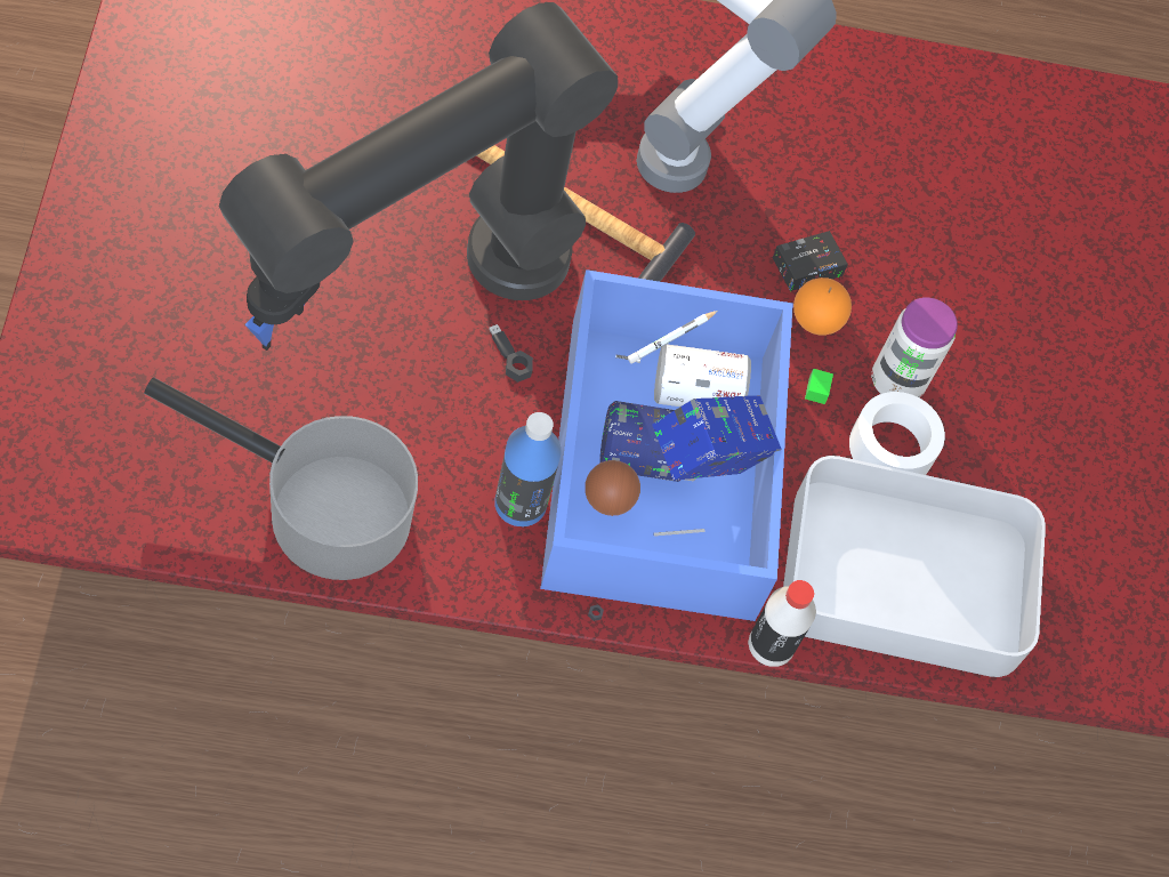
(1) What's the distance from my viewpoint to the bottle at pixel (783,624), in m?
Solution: Around 2.24 m
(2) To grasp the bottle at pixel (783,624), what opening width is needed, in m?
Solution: Around 0.05 m
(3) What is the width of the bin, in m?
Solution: Around 0.31 m
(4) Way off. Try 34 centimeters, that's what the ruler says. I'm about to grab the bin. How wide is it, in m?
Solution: 0.34 m
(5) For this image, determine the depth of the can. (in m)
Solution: Around 2.6 m
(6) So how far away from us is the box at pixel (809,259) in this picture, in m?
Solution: Around 2.82 m
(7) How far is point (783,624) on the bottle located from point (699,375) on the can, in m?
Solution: Around 0.36 m
